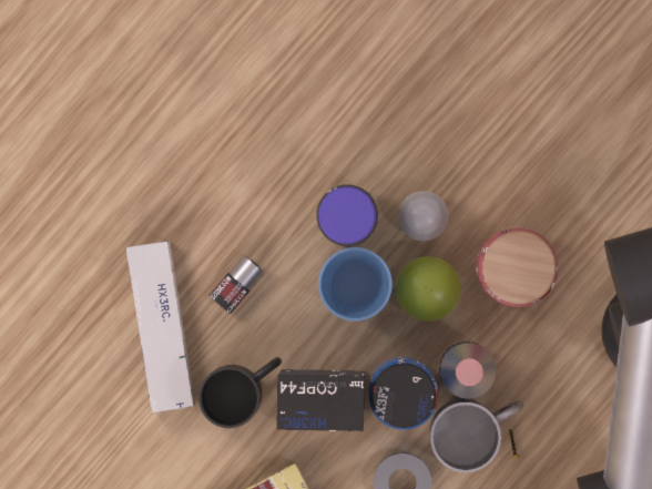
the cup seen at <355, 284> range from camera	374 cm
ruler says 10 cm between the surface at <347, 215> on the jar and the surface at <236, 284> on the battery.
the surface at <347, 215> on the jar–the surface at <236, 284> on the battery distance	10 cm
